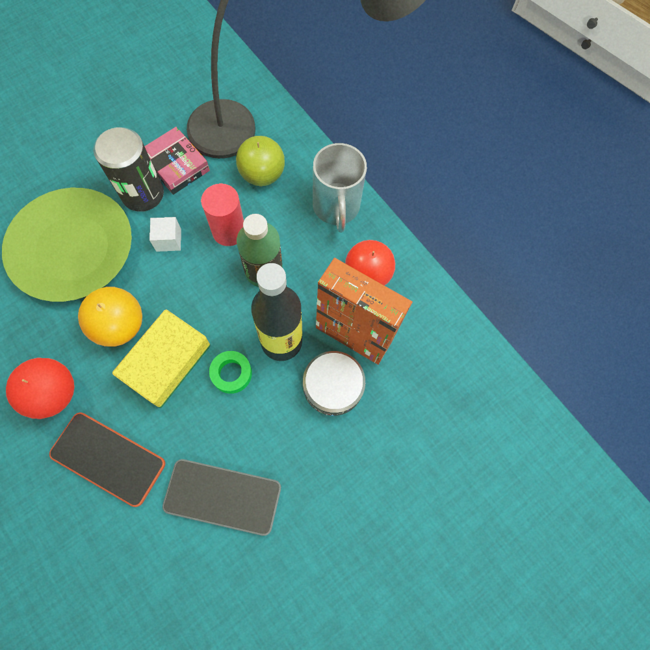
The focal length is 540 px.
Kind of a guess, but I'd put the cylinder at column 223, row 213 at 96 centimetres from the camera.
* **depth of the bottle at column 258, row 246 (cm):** 69
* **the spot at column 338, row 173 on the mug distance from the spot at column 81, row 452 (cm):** 54
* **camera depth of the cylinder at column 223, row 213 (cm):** 73
